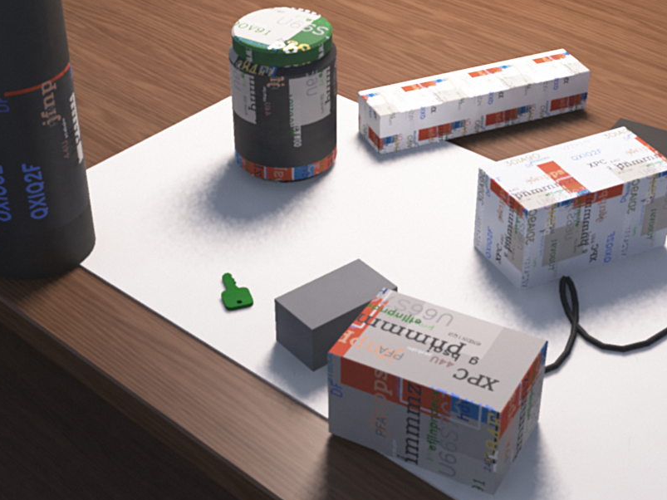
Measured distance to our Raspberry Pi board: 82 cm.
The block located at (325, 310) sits 82.4 cm from the camera.
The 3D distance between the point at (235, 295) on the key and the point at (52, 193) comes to 14.8 cm.
